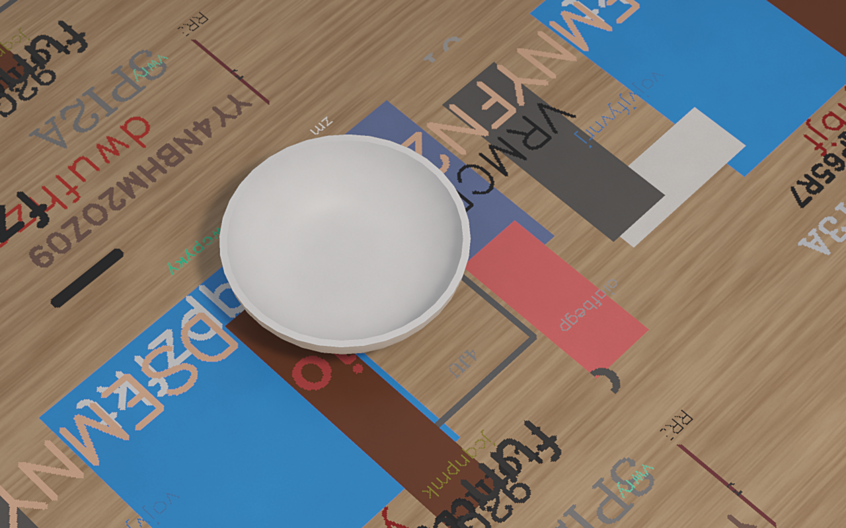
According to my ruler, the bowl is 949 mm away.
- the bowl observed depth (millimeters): 949
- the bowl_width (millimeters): 110
